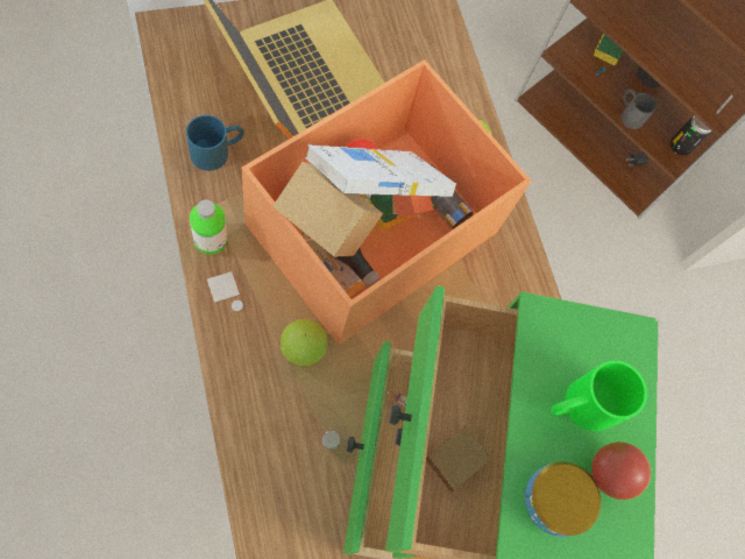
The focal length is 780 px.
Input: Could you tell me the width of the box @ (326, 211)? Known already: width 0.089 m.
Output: 0.089 m
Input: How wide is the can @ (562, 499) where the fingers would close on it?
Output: 0.088 m
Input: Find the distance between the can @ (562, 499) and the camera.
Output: 0.918 m
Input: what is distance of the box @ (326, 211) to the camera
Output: 1.245 m
